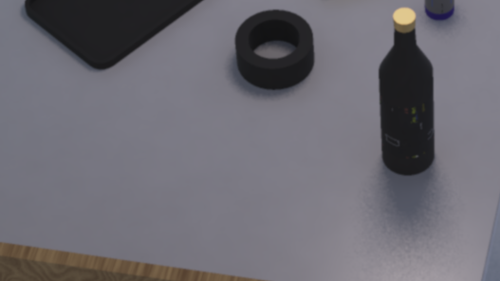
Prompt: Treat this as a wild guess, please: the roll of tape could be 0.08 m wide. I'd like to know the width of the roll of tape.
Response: 0.11 m.

